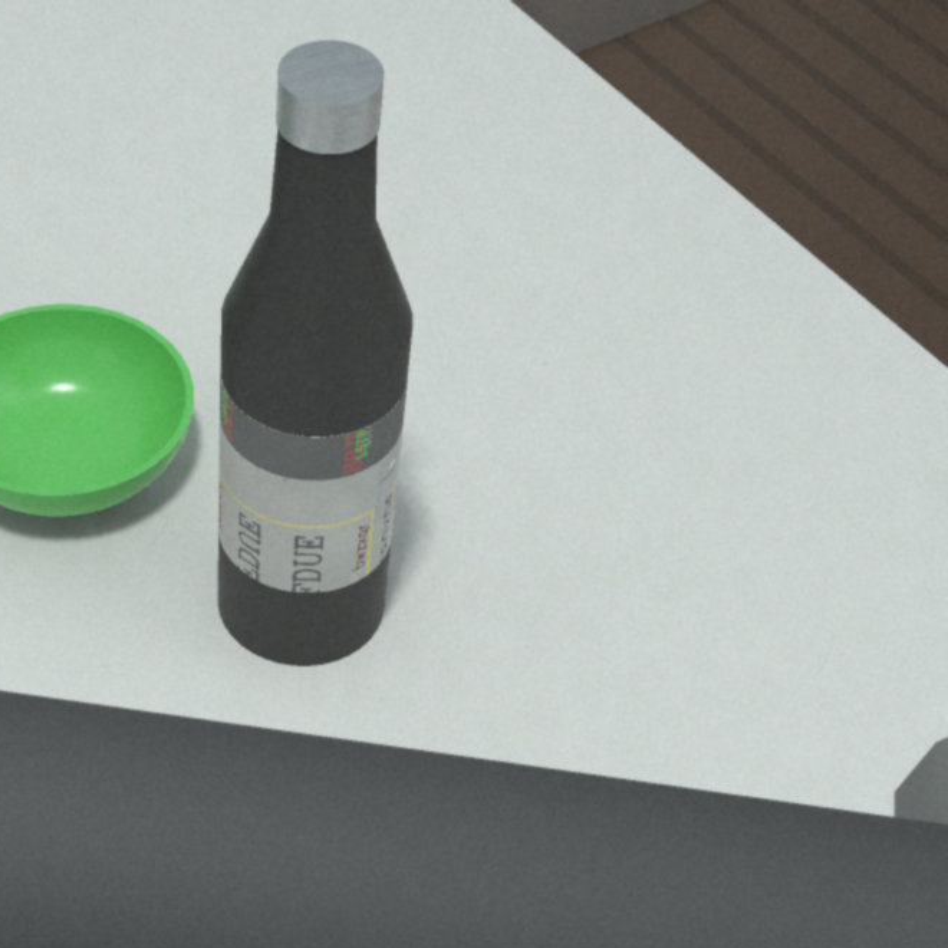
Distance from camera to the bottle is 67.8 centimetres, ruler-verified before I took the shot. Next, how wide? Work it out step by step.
Depth = 67.8 cm (given)
Edges: (222, 350), (408, 355)
Apparent size = sqrt((408 - 222)**2 + (355 - 350)**2) = 186 px
Focal length ~ 2230 px
Physical size = depth * apparent size / focal length = 67.8 * 186 / 2230 = 5.7 cm
